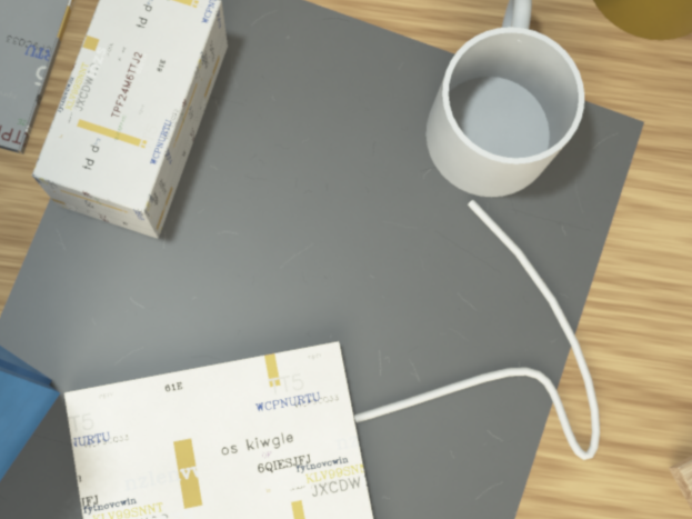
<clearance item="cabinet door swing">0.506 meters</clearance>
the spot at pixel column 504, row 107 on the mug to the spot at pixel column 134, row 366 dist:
0.267 meters
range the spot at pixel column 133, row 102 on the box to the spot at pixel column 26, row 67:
0.106 meters
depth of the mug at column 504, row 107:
0.719 meters
